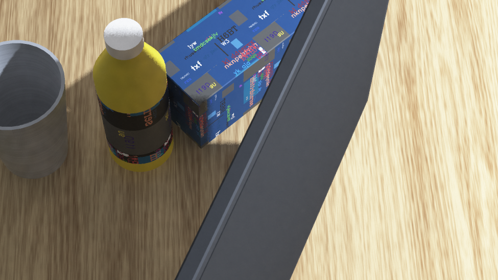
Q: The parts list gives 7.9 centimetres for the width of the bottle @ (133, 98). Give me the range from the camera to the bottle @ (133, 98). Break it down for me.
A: True span = 7.9 cm (your figure)
Edge pixels: (98, 102), (167, 87)
Span in the image = sqrt((167 - 98)^2 + (102 - 87)^2) = 71 px
Focal length: about 1050 px
Depth = focal length * true span / span in the image = 1050 * 7.9 / 71 = 116.8 cm
